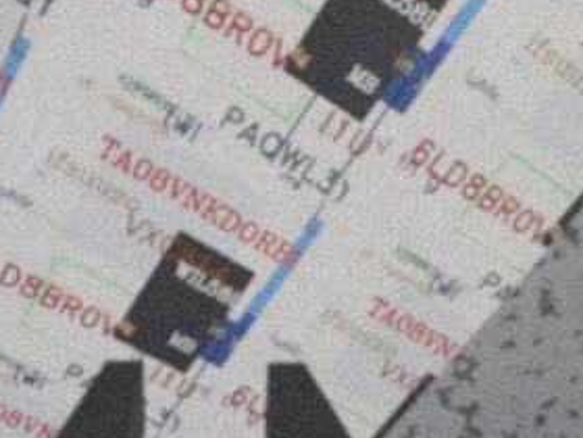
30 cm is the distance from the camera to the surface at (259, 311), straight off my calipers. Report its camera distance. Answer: 30 cm
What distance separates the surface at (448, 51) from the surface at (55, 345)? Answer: ~23.2 cm
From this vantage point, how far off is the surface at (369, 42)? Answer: ~26.8 cm
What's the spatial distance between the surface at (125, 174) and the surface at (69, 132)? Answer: ~3.1 cm
